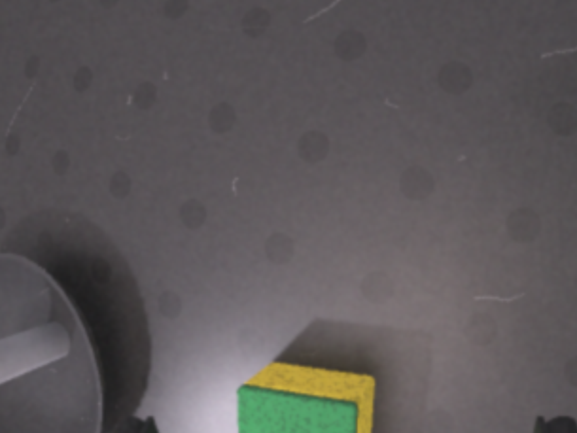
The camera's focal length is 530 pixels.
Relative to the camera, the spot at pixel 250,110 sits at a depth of 263 millimeters.
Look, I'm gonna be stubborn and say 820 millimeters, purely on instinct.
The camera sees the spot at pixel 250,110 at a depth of 263 millimeters.
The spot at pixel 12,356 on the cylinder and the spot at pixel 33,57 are 191 millimeters apart.
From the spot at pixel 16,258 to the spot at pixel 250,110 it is 162 millimeters.
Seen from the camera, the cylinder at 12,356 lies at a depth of 266 millimeters.
